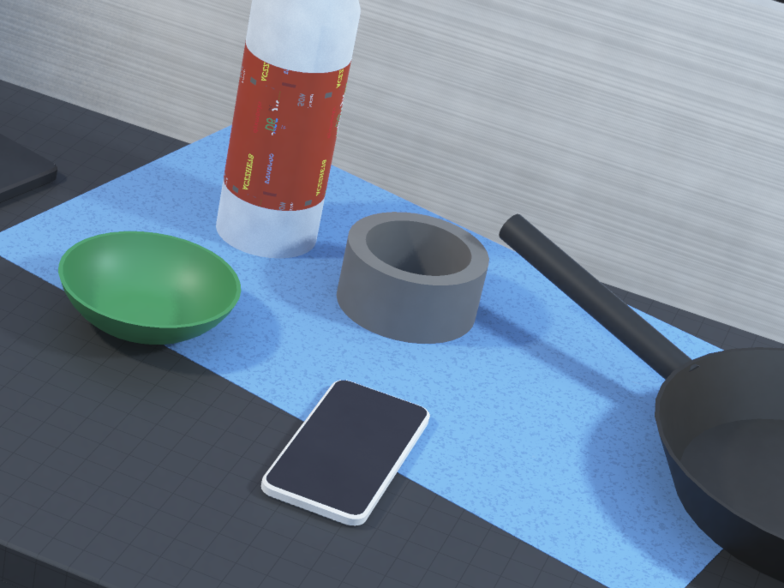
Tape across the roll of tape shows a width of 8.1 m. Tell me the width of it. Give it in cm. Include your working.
8.1 m can't be right, so I'll go by the picture.
Depth ≈ 143.4 cm
Edges: (342, 264), (481, 291)
Apparent size = sqrt((481 - 342)^2 + (291 - 264)^2) = 142 px
Focal length ≈ 2050 px
Physical size = depth * apparent size / focal length = 143.4 * 142 / 2050 = 9.9 cm
